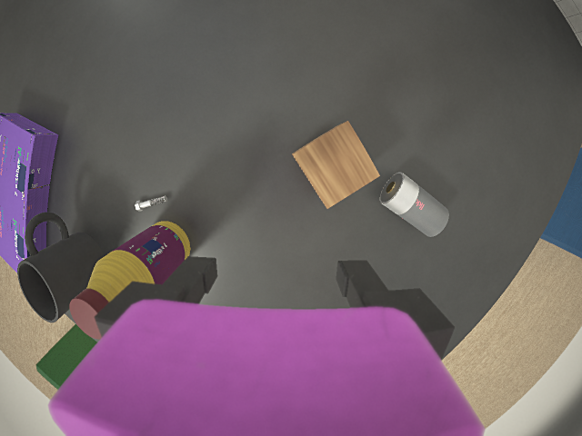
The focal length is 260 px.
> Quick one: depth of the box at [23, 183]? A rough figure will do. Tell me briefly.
Roughly 18cm.
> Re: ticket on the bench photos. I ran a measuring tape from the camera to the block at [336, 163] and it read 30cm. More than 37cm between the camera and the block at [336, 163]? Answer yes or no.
No.
